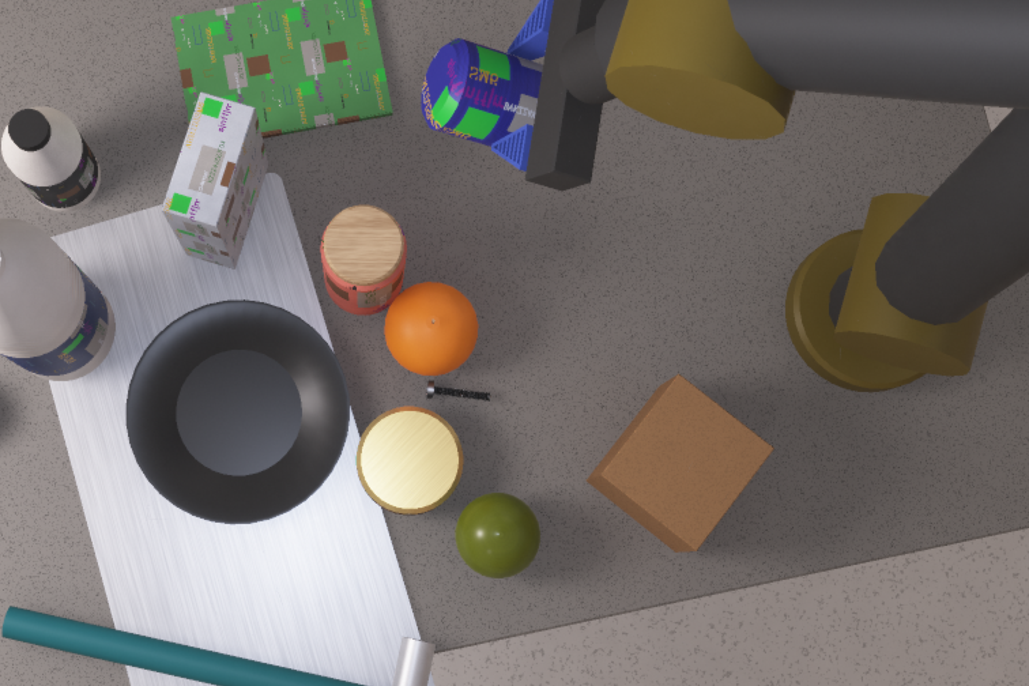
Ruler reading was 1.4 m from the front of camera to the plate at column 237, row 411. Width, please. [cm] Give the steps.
Distance: about 140.0 cm (as stated)
Edges: (125, 411), (349, 411)
Span in pixels = 349 - 125 = 224 px
Focal length: about 1680 px
Physical span = distance * span in pixels / focal length = 140.0 * 224 / 1680 = 18.7 cm
